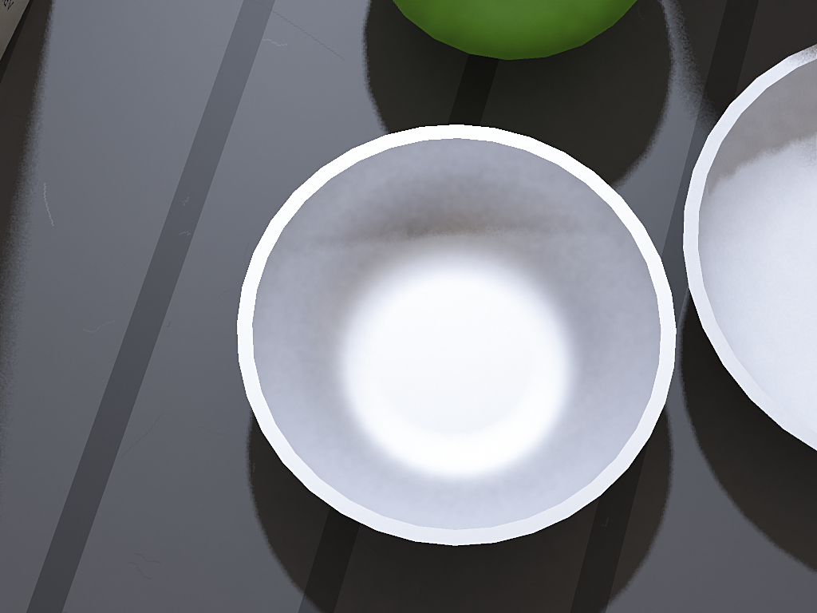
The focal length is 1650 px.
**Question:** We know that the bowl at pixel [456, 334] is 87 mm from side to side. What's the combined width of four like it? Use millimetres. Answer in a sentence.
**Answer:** It works out to 348 mm.

